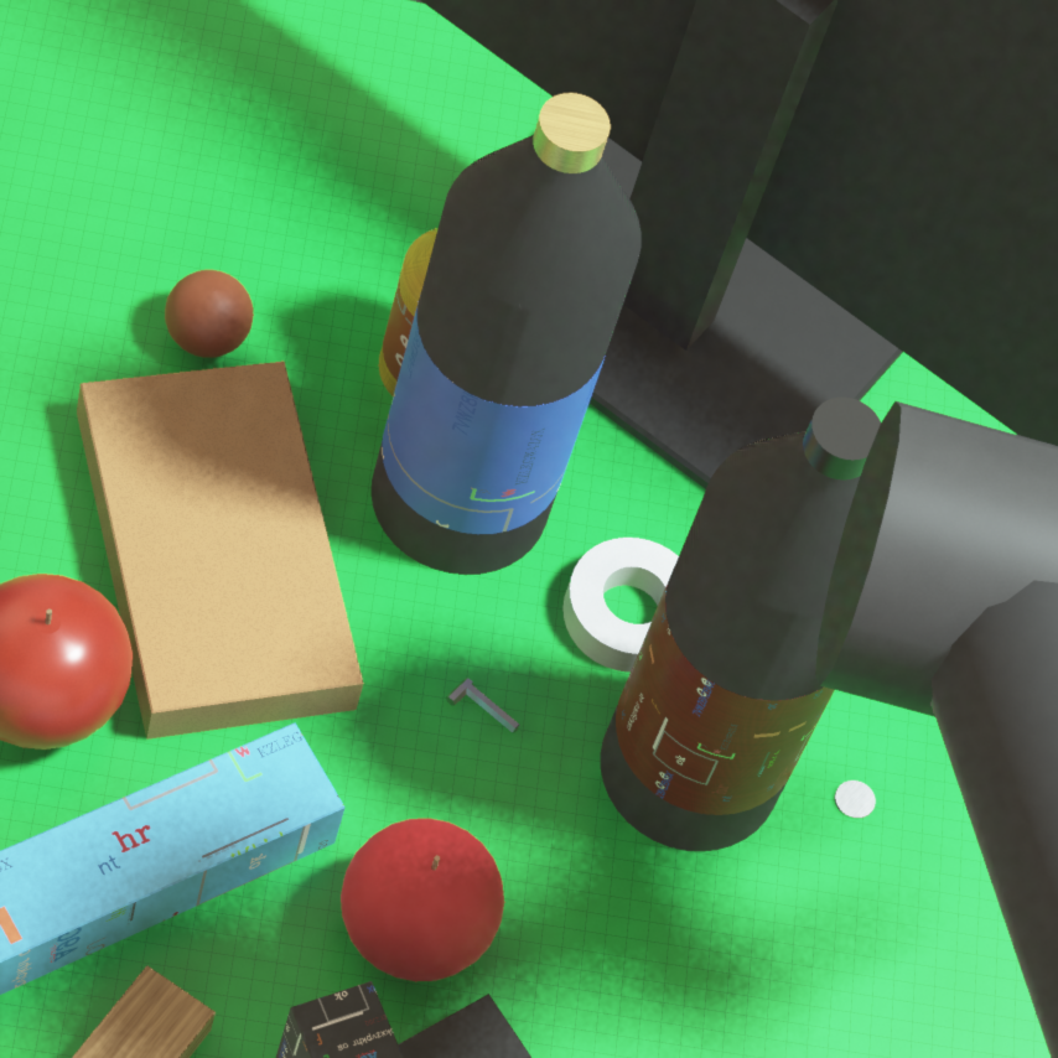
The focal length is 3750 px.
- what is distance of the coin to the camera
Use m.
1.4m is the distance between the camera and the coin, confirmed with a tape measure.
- 1.4m.
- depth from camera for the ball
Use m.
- 1.41m.
